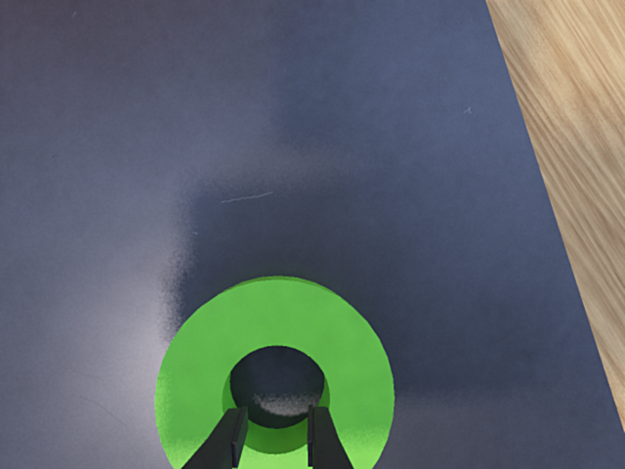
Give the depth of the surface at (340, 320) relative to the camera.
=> Roughly 135 mm.
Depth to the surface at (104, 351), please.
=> Close to 149 mm.
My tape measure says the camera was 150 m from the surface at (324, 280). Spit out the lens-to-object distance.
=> Roughly 154 mm. The 150 m figure must have the wrong number or unit.
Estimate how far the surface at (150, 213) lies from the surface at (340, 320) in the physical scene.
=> It comes to 73 mm.
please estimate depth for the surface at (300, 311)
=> I'd estimate 134 mm.
